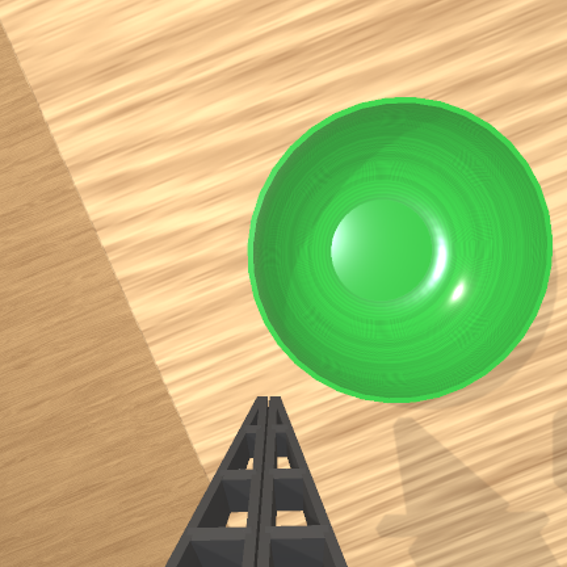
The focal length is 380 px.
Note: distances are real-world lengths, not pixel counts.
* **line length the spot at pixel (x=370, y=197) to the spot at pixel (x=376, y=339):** 9.1 cm
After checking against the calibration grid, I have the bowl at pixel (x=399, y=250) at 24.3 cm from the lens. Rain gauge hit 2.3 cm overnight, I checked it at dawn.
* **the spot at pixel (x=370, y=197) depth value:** 23.8 cm
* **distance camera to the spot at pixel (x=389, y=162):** 22.8 cm
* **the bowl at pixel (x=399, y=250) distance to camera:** 24.3 cm
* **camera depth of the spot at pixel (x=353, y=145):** 21.7 cm
